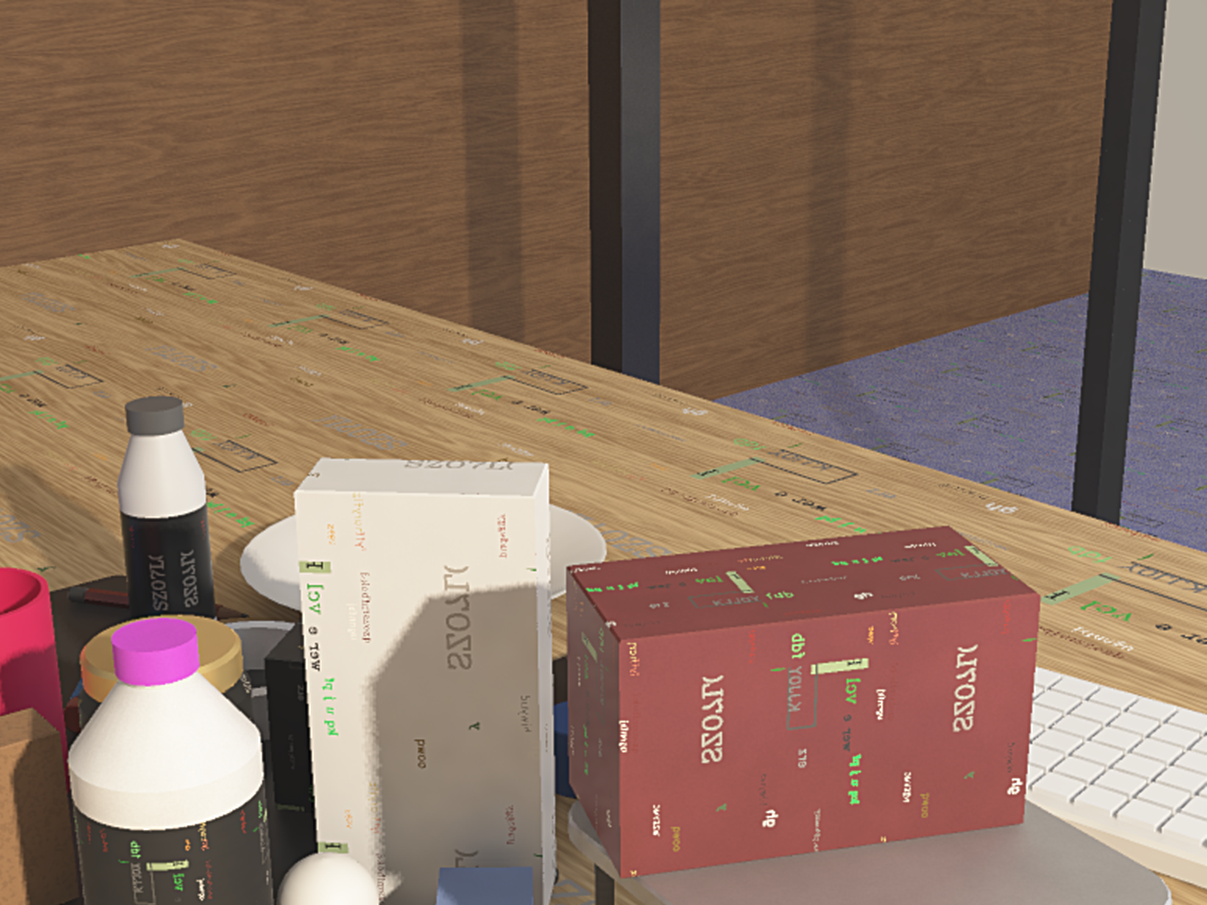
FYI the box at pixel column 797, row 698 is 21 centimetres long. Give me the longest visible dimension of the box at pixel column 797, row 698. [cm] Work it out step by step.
Real size = 21.0 cm (from the question)
Answer: 21.0 cm
